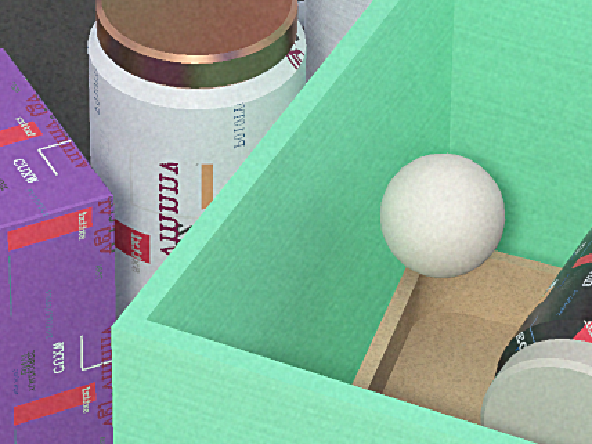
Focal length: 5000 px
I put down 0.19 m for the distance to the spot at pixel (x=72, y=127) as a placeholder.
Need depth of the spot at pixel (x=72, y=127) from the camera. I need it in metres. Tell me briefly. The camera is 1.96 m from the spot at pixel (x=72, y=127).
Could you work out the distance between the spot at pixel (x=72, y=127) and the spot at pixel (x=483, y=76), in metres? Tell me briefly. Just about 0.22 m.
